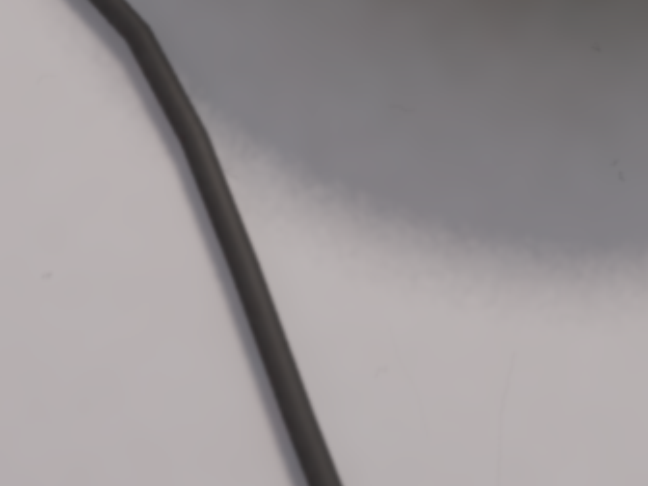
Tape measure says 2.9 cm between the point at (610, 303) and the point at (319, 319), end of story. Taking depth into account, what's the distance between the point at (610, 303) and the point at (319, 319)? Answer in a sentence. The stated value is 2.9 cm.
